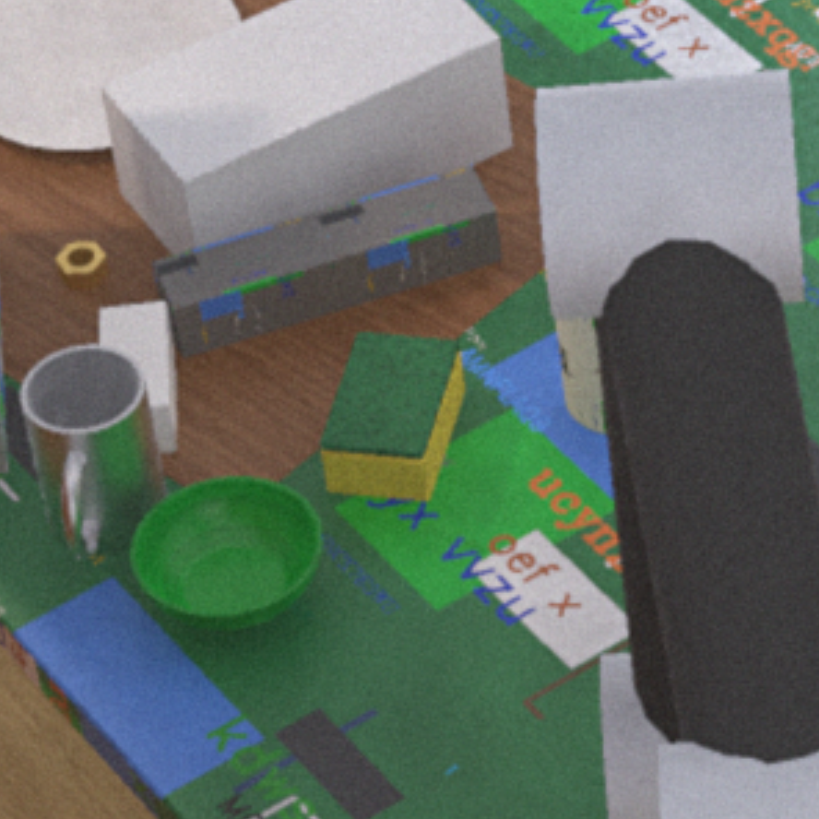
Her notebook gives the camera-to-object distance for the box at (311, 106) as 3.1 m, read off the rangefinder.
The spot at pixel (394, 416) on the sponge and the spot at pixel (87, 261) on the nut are 0.3 m apart.
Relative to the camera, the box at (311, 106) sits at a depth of 3.1 m.
